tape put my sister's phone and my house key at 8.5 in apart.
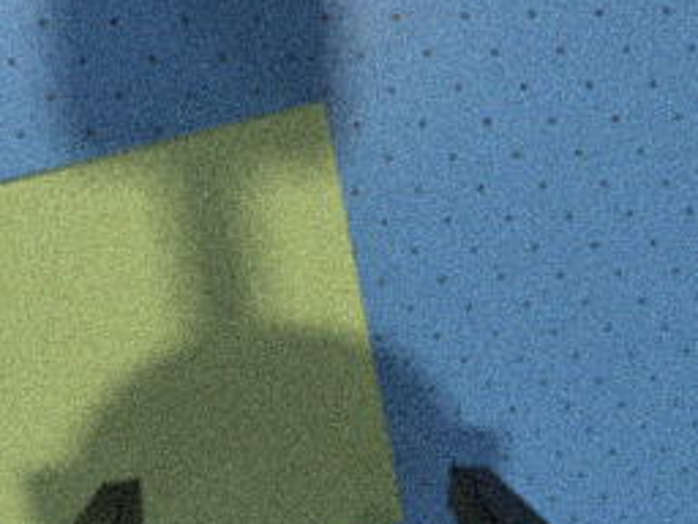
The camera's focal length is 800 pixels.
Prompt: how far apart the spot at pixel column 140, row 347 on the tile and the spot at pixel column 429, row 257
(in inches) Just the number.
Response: 2.4

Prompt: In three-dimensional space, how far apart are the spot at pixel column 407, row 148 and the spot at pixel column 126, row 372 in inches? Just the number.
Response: 2.8

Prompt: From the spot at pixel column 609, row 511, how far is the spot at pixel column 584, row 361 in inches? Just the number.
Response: 1.7

